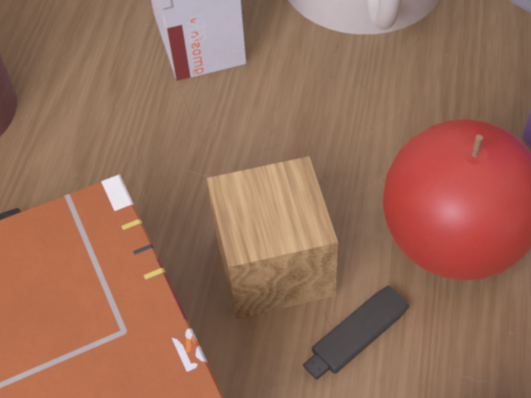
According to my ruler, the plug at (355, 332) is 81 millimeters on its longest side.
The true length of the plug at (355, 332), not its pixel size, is 81 millimeters.
